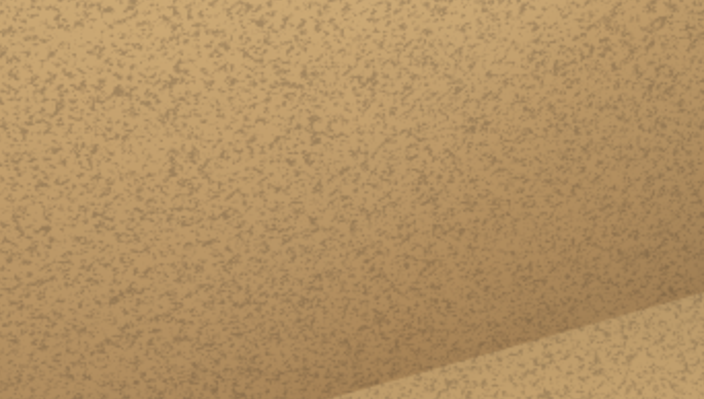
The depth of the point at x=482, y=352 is 17.2 inches.
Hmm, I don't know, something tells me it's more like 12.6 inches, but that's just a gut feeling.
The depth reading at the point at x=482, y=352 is 17.2 inches.
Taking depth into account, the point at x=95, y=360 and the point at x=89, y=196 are 2.4 inches apart.
